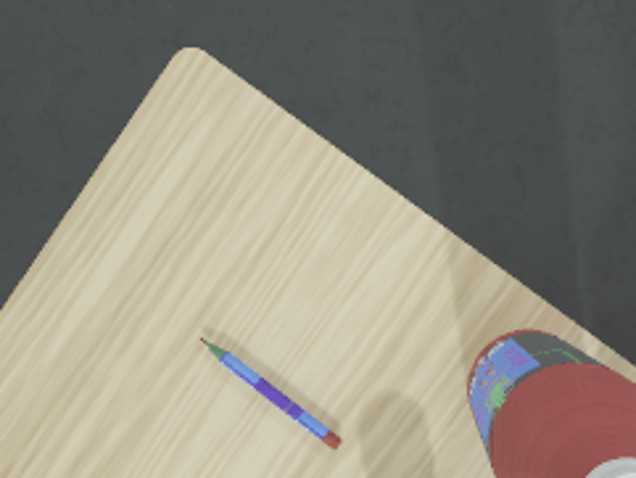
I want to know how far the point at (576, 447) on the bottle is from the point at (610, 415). approximately 0.7 inches
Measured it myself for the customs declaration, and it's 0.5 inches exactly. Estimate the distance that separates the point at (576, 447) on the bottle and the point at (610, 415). 0.5 inches
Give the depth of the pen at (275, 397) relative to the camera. approximately 10.9 inches
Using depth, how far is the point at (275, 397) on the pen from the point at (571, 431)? approximately 5.6 inches
